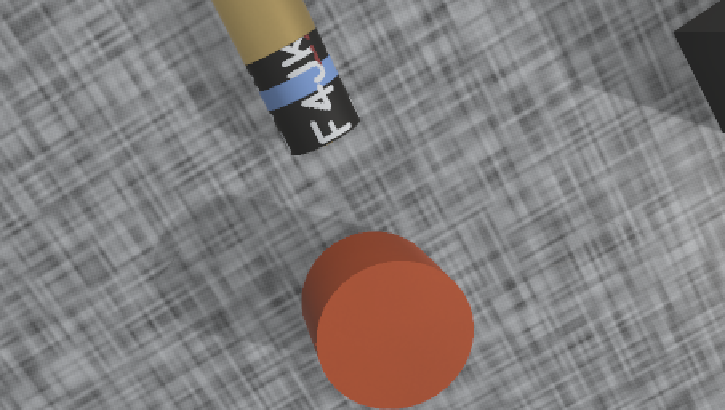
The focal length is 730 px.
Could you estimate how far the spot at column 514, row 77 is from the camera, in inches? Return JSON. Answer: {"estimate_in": 8.6}
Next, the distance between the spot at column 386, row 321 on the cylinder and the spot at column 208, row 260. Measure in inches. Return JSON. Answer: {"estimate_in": 2.2}
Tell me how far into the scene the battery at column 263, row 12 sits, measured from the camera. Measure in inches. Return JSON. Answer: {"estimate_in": 7}
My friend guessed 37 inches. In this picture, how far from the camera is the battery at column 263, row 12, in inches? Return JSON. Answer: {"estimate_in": 7}
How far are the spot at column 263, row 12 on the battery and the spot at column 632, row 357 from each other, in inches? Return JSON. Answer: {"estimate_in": 6.4}
